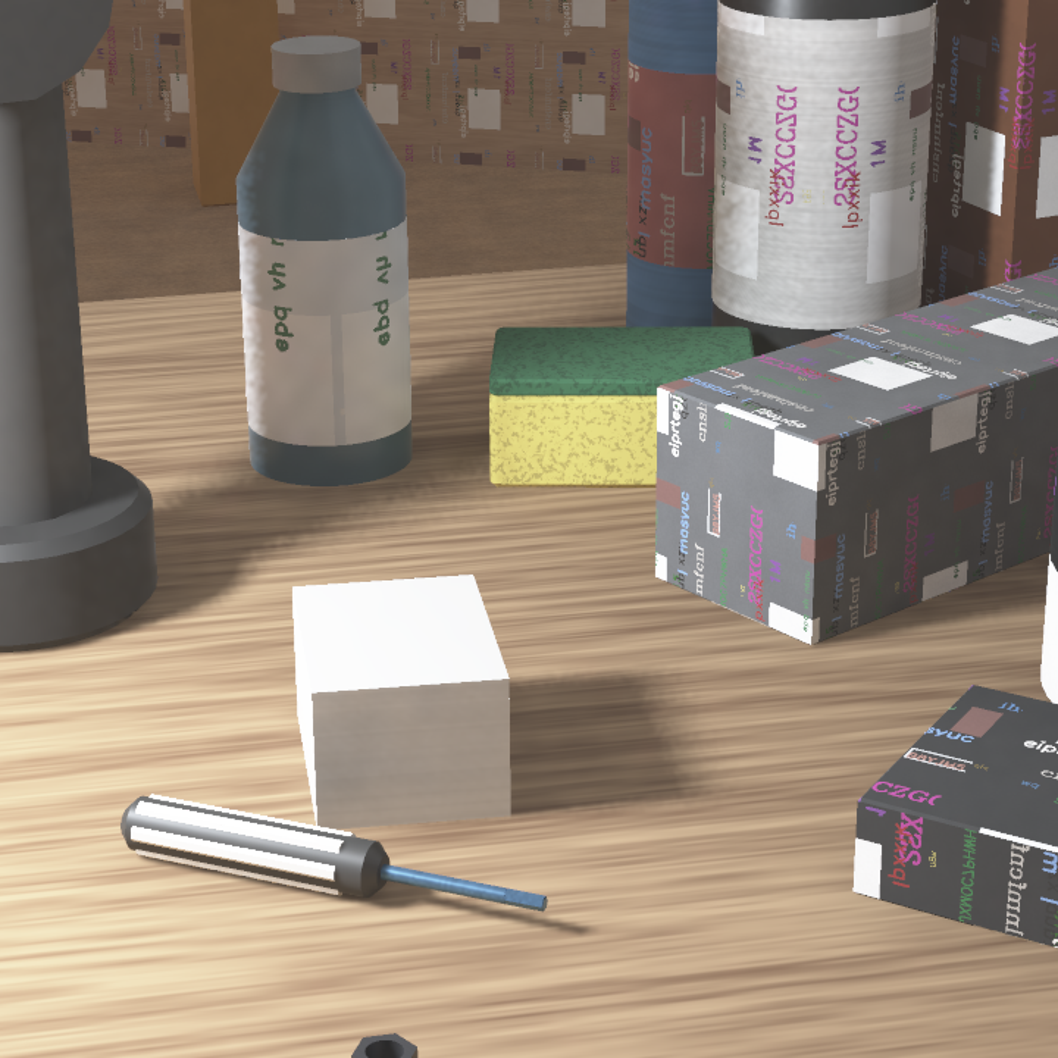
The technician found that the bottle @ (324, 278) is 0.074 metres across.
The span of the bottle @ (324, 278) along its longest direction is 0.199 metres.
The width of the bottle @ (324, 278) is 0.074 metres.
